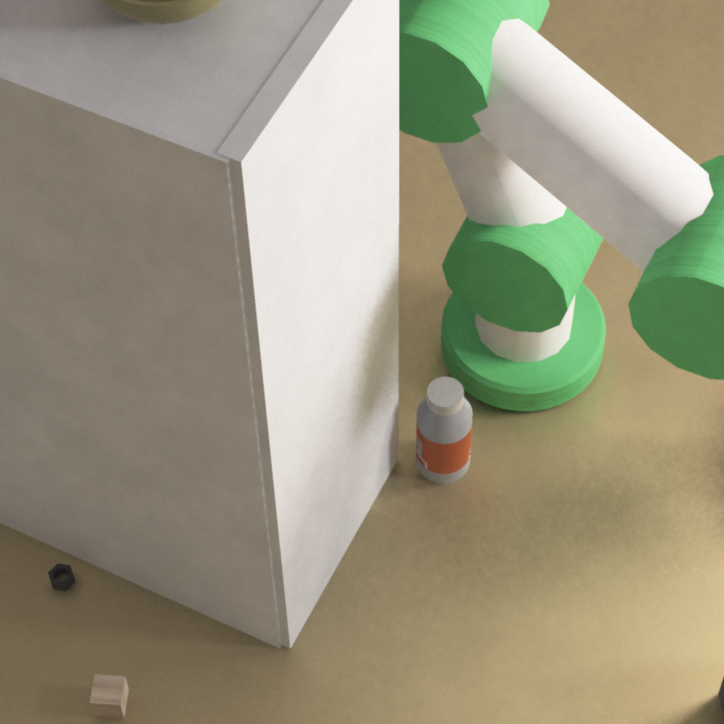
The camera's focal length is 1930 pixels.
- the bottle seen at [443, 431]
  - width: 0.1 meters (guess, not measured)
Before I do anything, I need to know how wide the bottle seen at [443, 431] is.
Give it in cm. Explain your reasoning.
Depth ≈ 159.2 cm
Opposite edges: (417, 429), (471, 430)
Apparent span = √((471 - 417)² + (430 - 429)²) = 54 px
True span = depth × apparent span / focal length = 159.2 × 54 / 1930 = 4.5 cm
